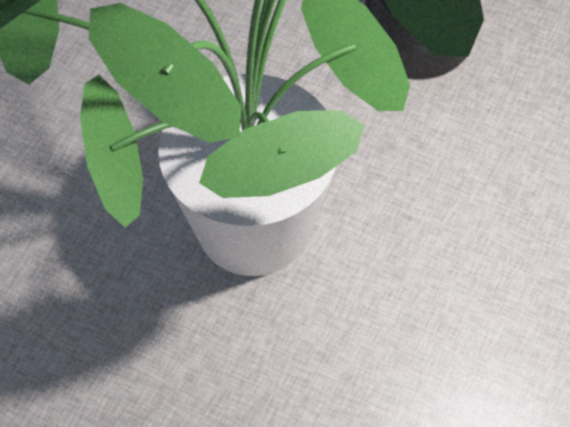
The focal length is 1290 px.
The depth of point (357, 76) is 0.696 metres.
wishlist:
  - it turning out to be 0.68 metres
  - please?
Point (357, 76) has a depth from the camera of 0.696 metres.
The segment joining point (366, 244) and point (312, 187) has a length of 0.101 metres.
